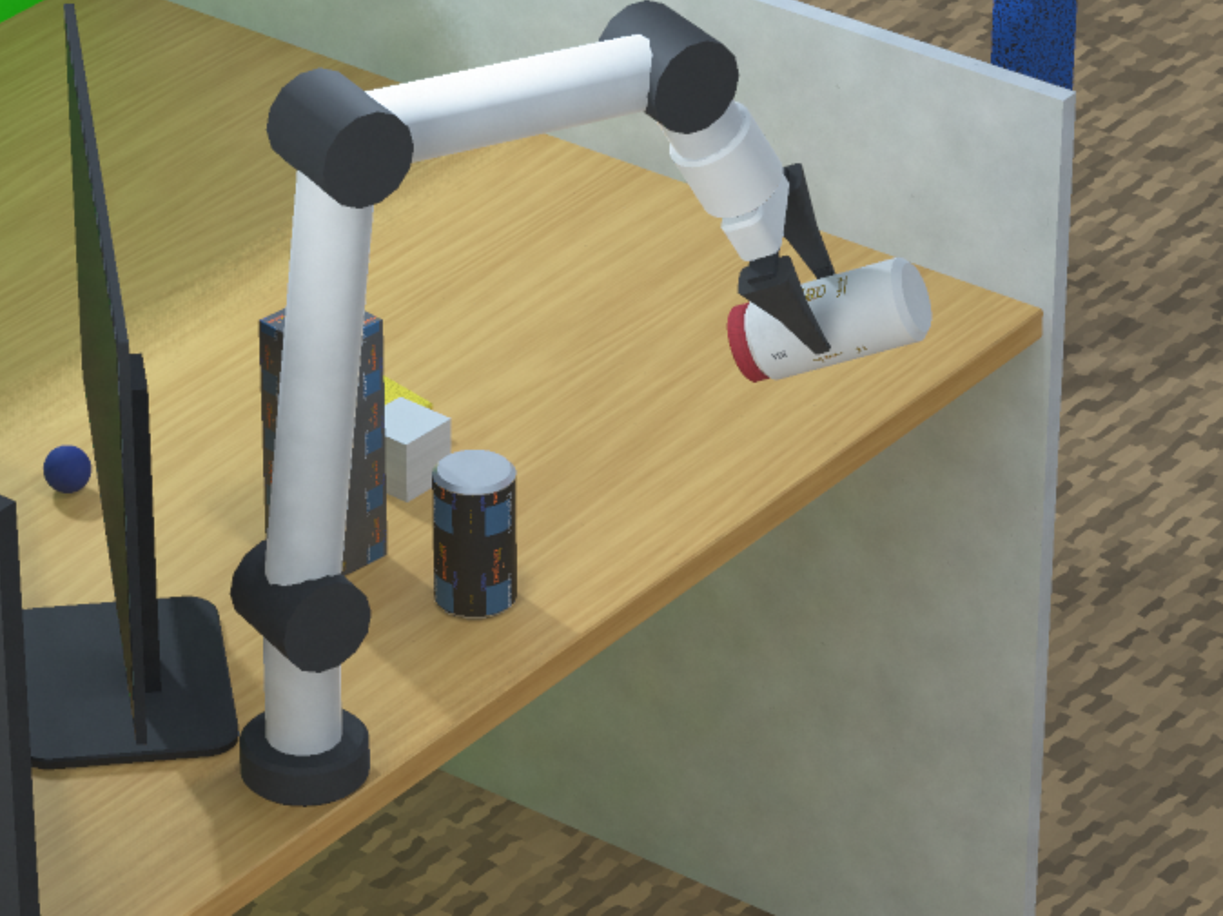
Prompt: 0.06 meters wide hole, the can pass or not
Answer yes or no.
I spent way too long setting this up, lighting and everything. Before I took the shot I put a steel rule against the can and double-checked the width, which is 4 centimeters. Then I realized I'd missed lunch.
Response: yes

